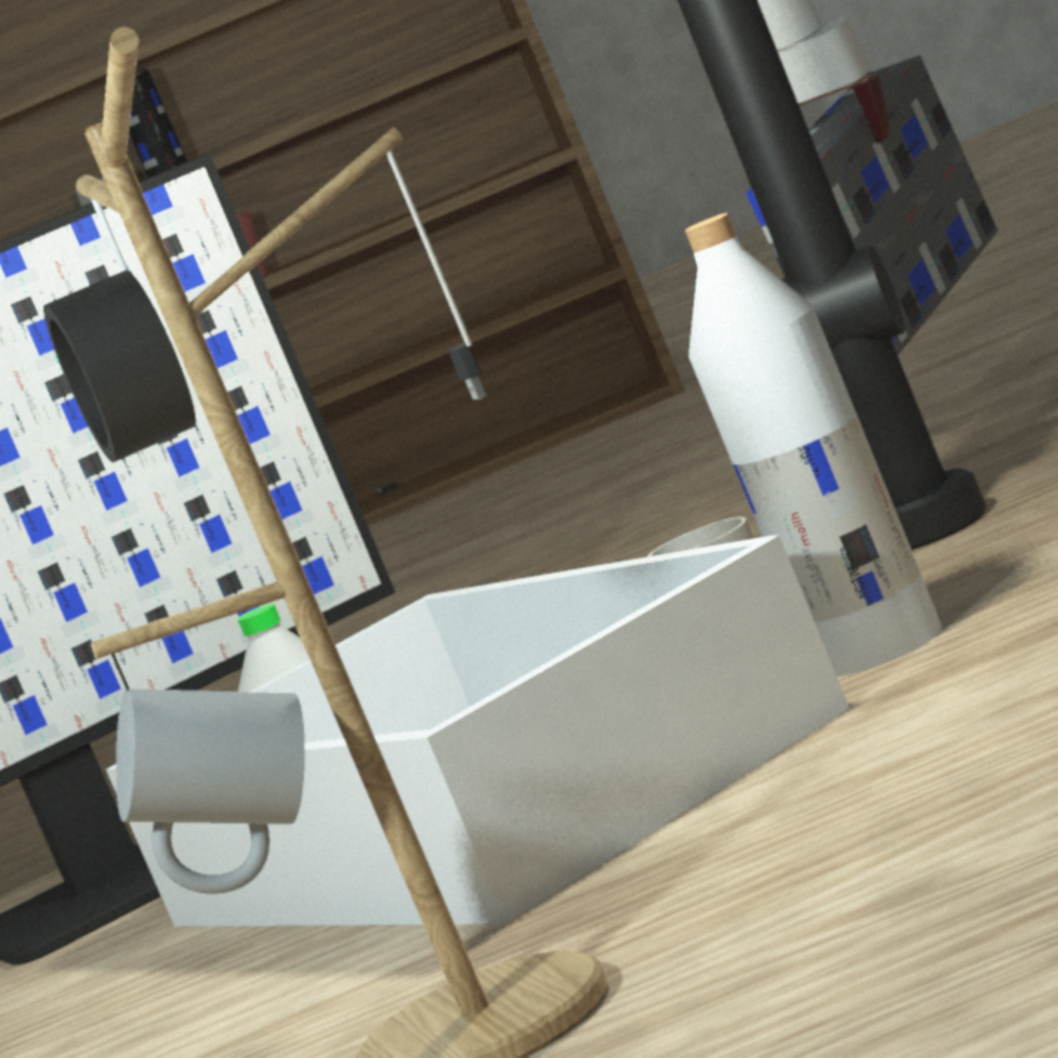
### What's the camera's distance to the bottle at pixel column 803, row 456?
2.02 meters.

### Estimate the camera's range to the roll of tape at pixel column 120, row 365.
1.62 meters.

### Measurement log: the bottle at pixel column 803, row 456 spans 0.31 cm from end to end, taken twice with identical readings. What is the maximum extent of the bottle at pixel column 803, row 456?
About 0.31 meters, going by the photo. Is 0.31 cm a typo?

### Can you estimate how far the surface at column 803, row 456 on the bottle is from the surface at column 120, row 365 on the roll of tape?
0.58 meters.

